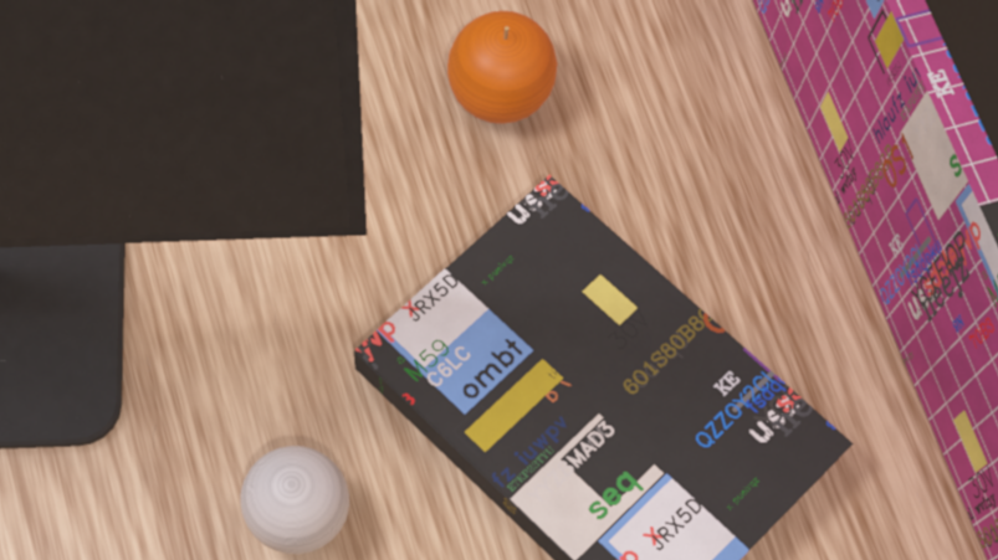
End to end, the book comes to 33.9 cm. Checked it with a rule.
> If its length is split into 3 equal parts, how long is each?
It works out to 11.3 cm.
